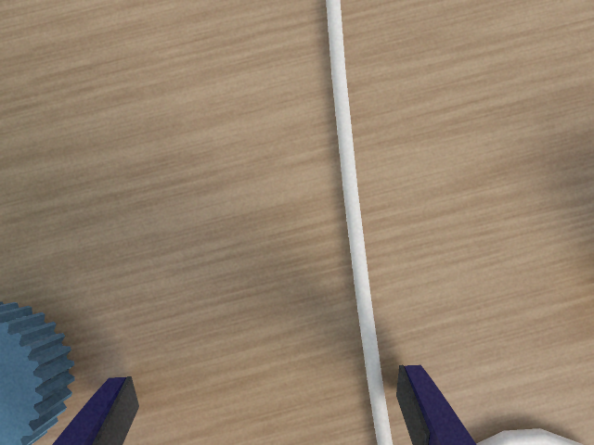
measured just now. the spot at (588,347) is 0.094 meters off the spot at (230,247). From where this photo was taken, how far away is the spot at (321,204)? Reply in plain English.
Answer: The distance from the camera to the spot at (321,204) is 0.095 meters.
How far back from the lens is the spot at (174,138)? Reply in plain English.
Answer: The depth of the spot at (174,138) is 0.096 meters.
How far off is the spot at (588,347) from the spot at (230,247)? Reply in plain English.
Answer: Measured point to point, the spot at (230,247) and the spot at (588,347) are 0.094 meters apart.
